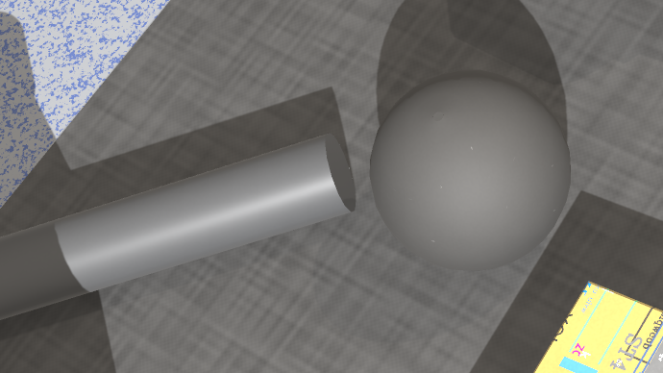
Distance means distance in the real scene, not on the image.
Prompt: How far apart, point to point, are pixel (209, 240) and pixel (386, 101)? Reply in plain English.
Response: About 72 millimetres.

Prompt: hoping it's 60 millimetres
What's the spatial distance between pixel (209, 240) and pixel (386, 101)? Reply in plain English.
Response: About 72 millimetres apart.

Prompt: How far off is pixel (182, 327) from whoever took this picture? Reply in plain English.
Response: Approximately 628 millimetres.

